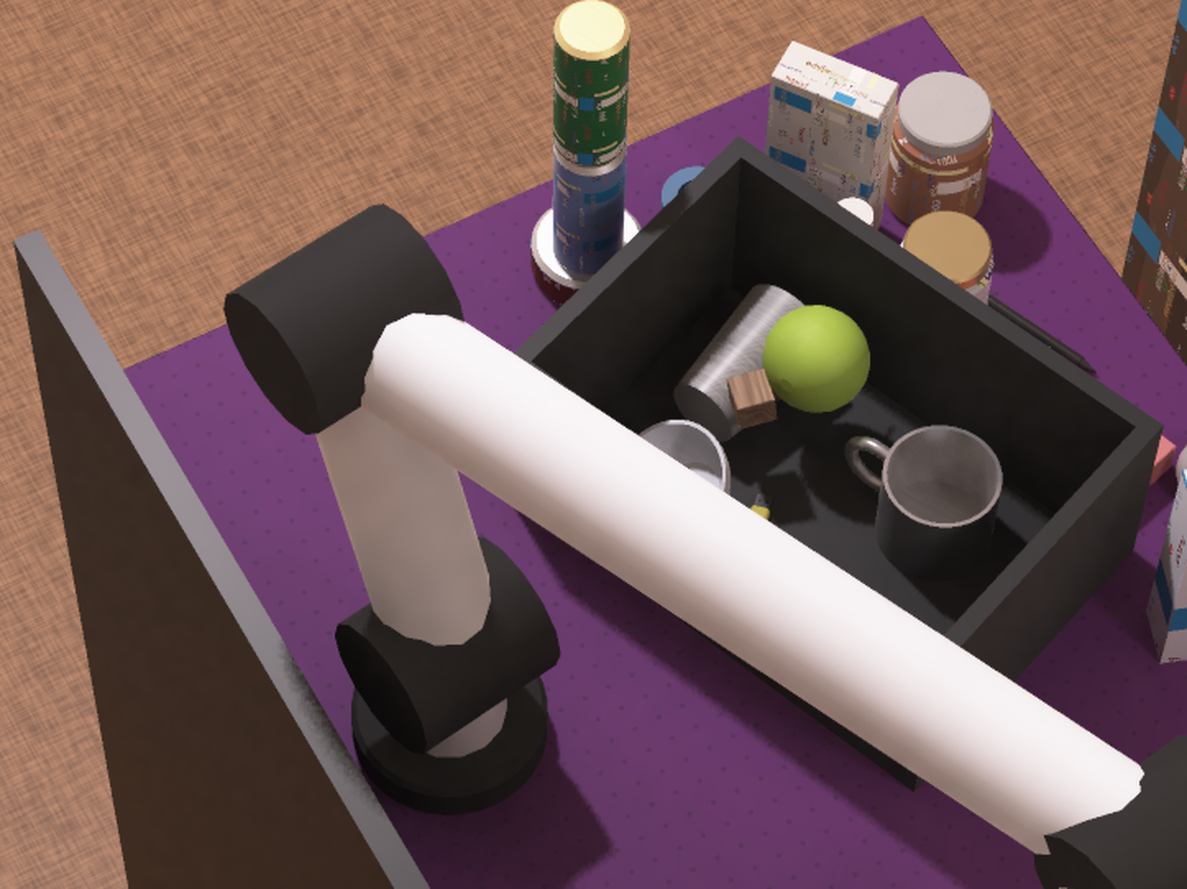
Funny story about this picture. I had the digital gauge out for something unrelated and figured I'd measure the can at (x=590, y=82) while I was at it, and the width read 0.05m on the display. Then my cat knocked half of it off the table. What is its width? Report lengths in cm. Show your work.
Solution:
Real size ≈ 5.0 cm (given)
So the width is 5.0 cm.
